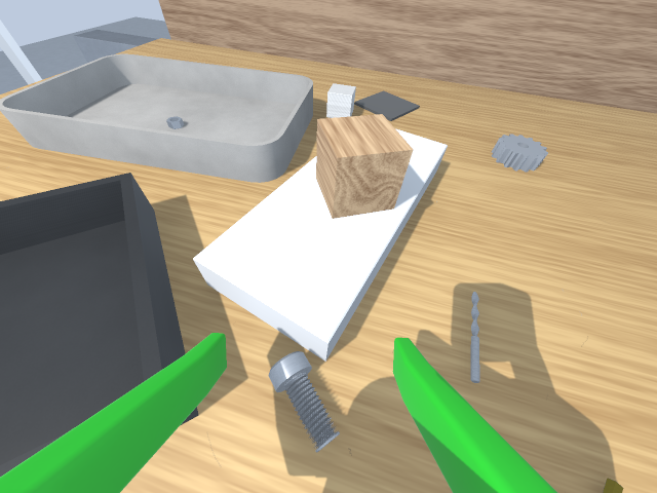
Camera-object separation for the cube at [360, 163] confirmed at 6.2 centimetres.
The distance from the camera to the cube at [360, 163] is 6.2 centimetres.
